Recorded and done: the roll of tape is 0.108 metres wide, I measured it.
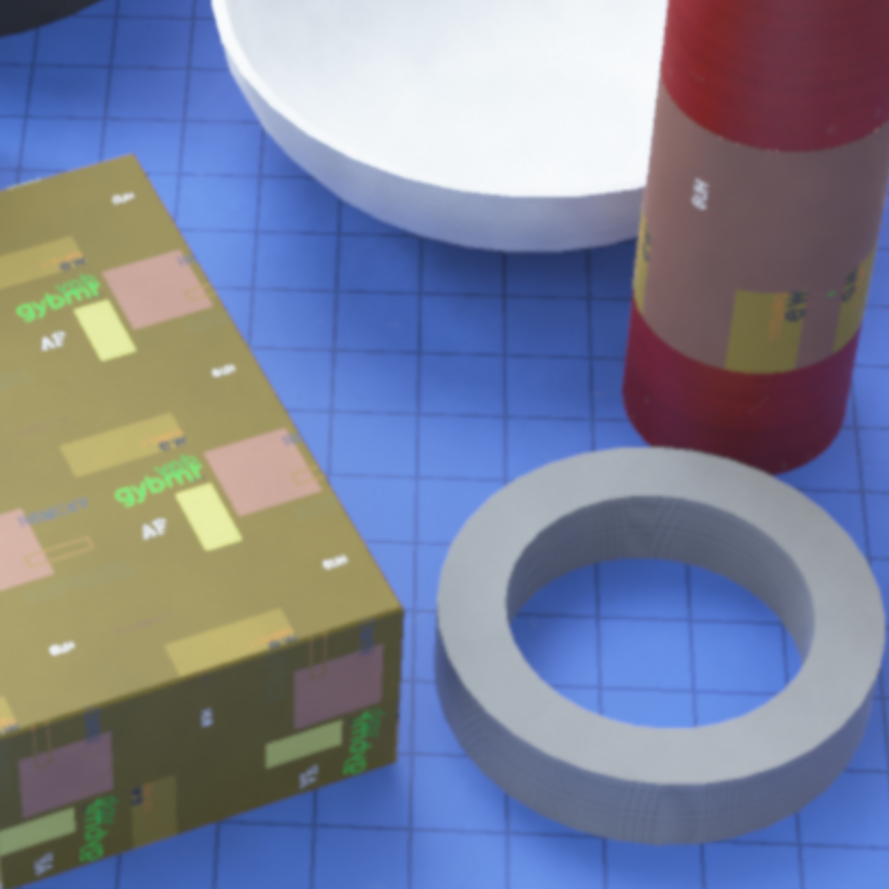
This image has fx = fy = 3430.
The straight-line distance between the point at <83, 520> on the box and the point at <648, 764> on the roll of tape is 0.147 metres.
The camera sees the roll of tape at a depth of 0.818 metres.
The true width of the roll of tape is 0.108 metres.
